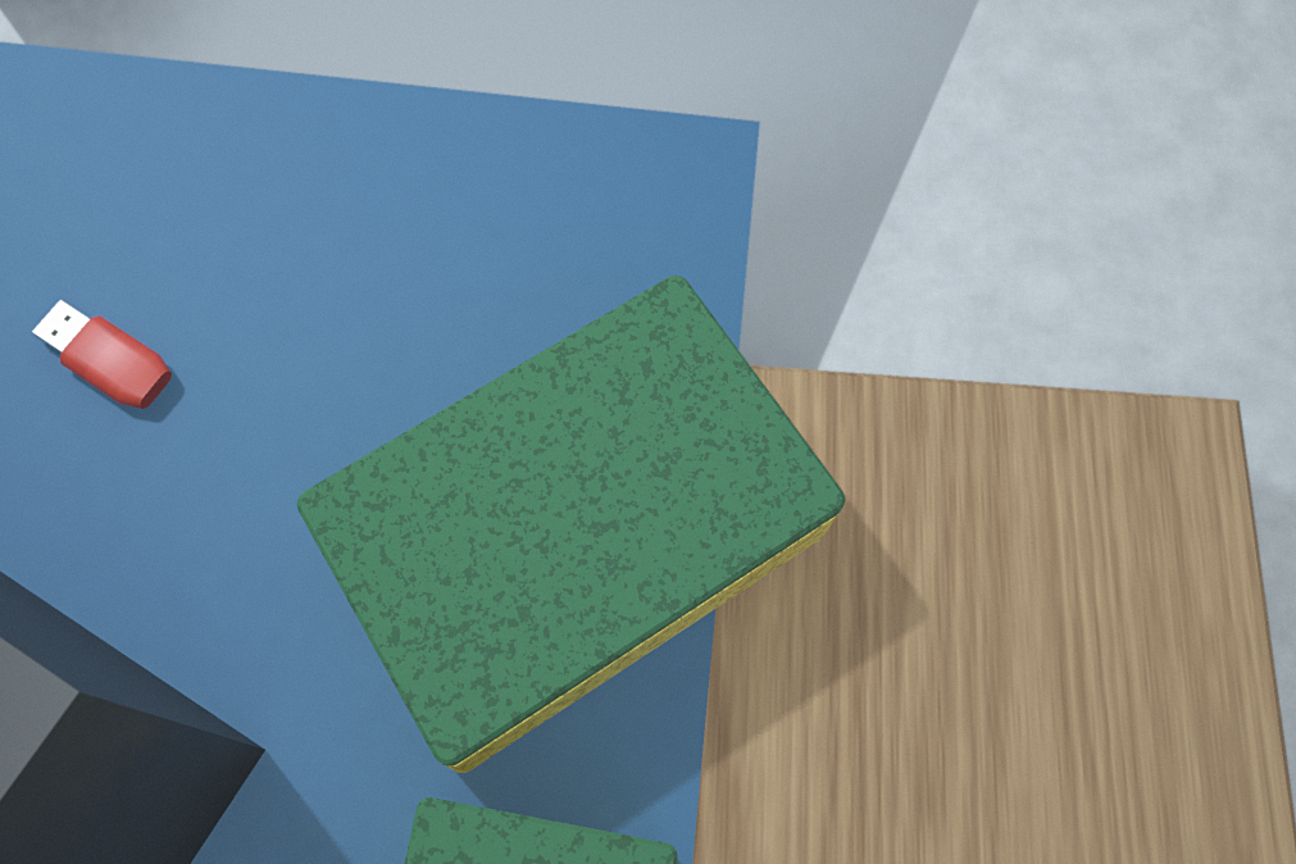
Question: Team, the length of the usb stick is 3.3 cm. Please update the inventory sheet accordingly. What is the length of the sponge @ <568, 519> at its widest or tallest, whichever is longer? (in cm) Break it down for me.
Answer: Depth ≈ 29.9 cm
Opposite edges: (370, 641), (765, 387)
Size in the image = √((765 - 370)² + (641 - 387)²) = 470 px
Focal length ≈ 1240 px
Physical size = depth · size in the image / focal length = 29.9 · 470 / 1240 = 11.3 cm
